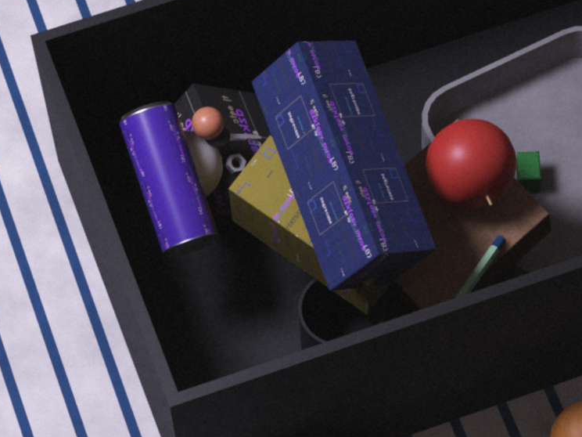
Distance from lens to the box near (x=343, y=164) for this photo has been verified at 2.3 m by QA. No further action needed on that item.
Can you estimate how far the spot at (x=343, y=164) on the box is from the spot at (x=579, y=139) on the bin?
0.4 m.

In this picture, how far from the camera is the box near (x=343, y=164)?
2.3 m.

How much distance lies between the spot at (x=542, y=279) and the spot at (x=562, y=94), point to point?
0.4 m.

